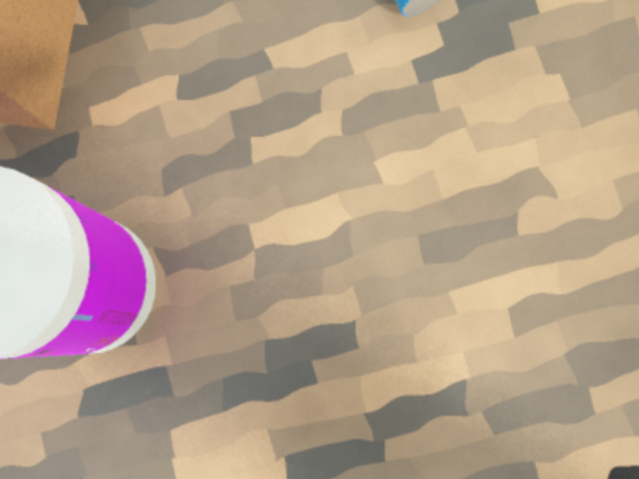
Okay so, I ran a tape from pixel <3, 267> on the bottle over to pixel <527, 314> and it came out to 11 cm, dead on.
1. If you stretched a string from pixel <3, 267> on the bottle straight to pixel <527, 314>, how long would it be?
11 cm
